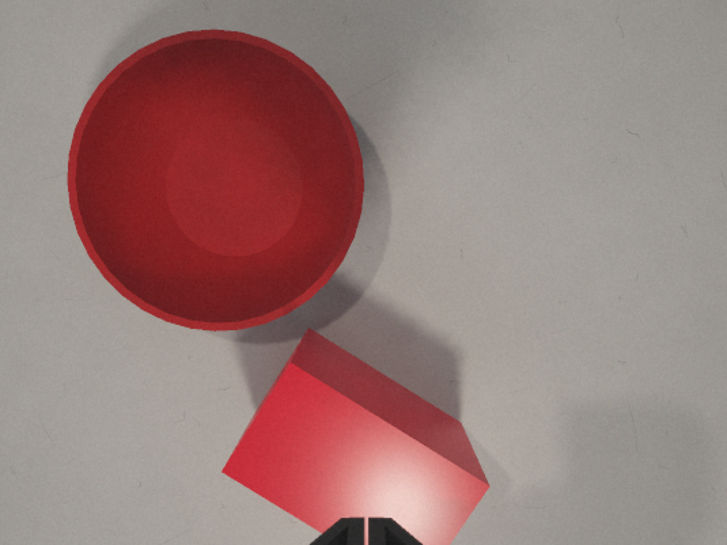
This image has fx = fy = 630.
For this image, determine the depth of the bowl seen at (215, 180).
About 0.254 m.
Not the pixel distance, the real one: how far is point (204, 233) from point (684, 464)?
About 0.221 m.
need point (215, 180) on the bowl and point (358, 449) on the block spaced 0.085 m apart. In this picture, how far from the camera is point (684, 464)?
About 0.267 m.
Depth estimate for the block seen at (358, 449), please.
About 0.203 m.
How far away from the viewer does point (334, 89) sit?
About 0.254 m.
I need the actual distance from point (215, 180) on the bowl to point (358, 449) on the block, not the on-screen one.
About 0.121 m.
